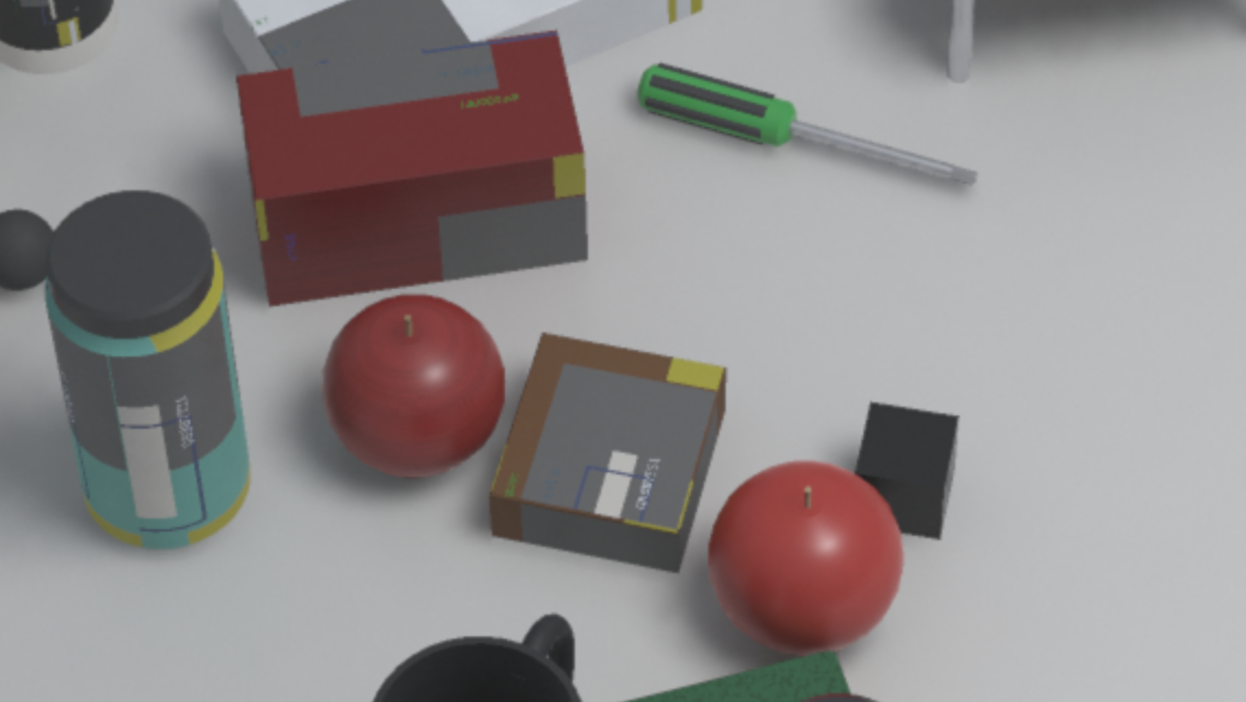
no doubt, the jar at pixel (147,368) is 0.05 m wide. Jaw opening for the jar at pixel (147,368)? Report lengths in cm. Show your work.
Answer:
Actual size = 5.0 cm (as stated)
So the width is 5.0 cm.
